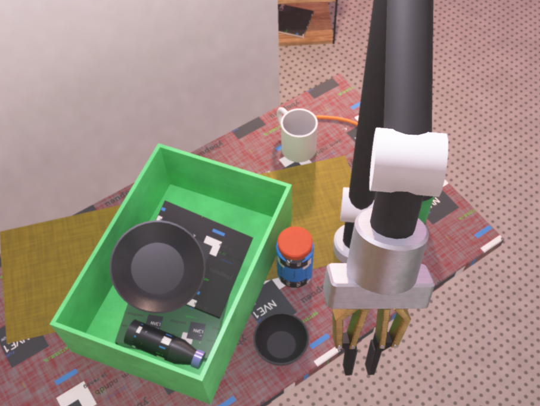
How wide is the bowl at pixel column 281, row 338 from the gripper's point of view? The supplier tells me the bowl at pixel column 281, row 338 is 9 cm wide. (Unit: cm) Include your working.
Actual span = 9.0 cm (from the question)
Answer: 9.0 cm
